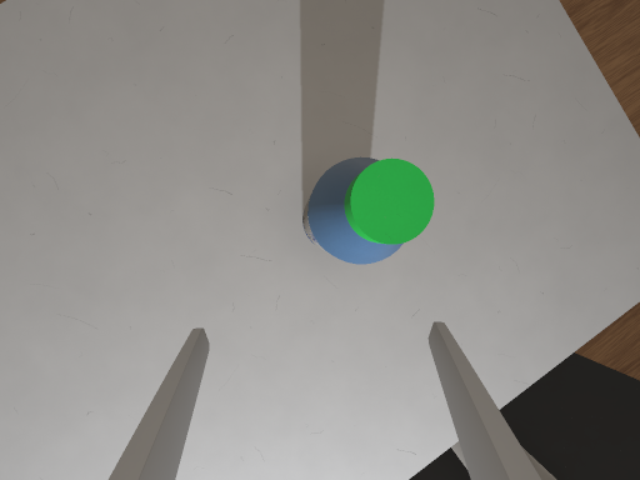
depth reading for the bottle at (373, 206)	10.5 centimeters.
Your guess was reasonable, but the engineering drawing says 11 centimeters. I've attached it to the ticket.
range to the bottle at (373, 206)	11 centimeters.
